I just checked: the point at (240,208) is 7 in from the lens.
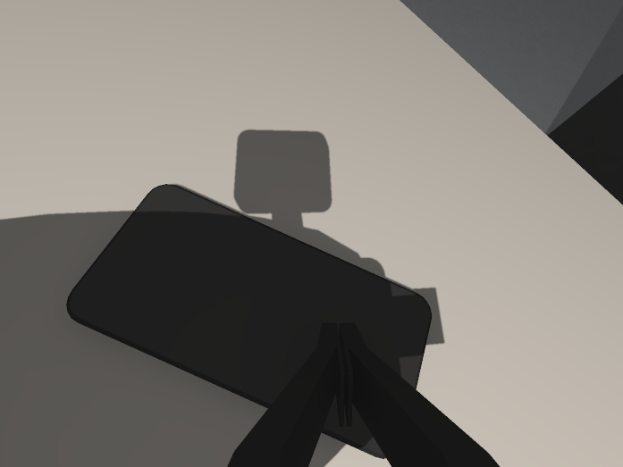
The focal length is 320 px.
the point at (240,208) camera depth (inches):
7
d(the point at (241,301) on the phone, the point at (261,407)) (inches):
2
